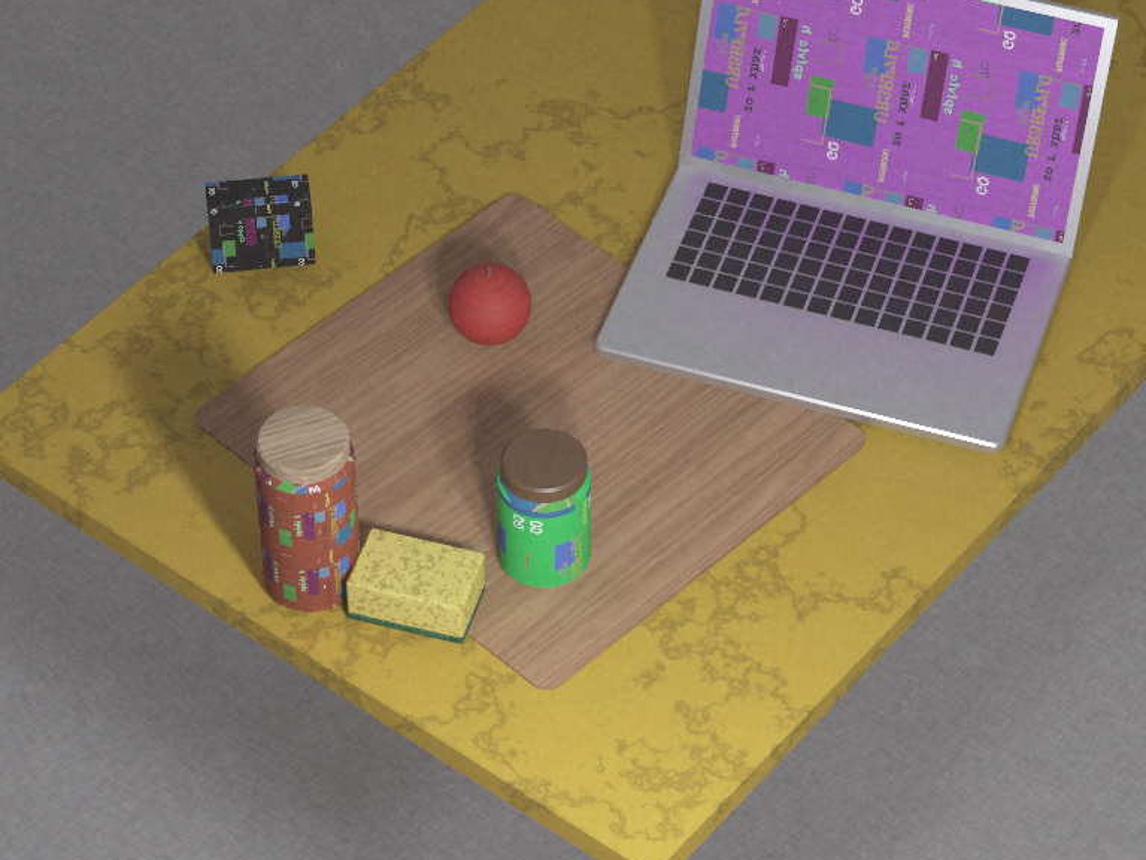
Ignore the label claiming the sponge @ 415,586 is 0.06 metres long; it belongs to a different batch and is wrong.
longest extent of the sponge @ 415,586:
0.09 metres.
